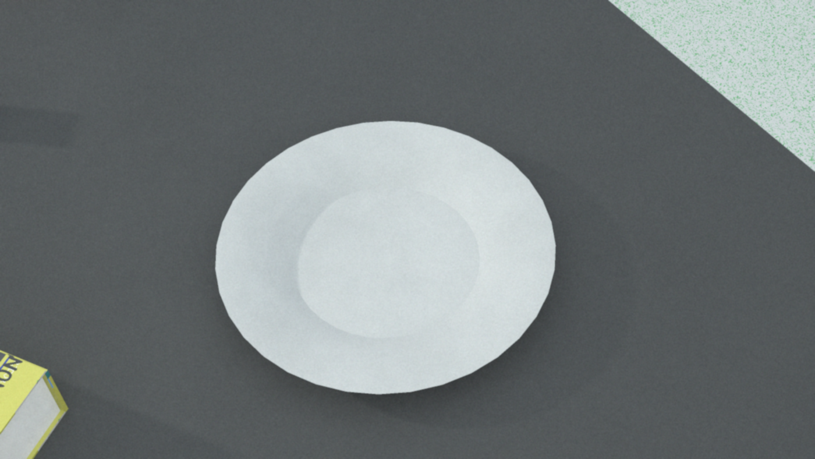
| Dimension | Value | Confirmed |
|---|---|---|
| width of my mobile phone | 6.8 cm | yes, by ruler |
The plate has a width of 15 cm.
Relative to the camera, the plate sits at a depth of 52.5 cm.
